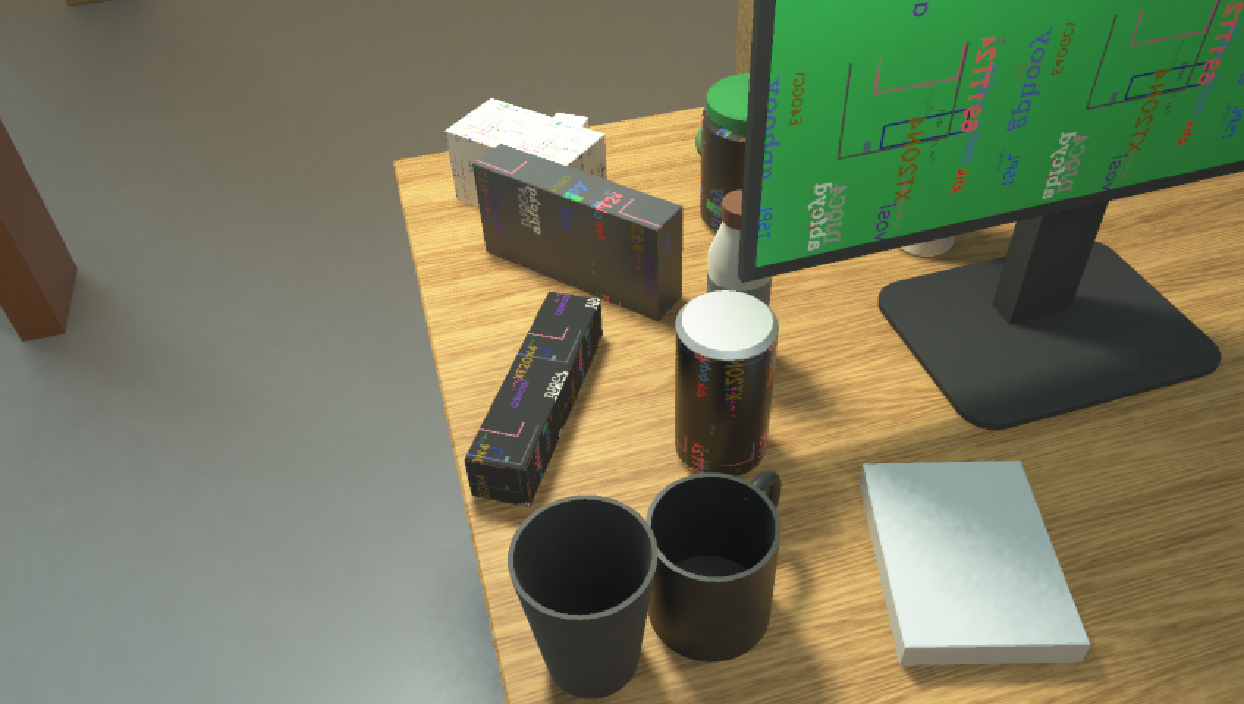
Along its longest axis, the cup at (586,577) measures 11.2 cm.
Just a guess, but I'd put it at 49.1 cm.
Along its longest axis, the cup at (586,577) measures 11.2 cm.
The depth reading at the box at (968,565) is 62.1 cm.
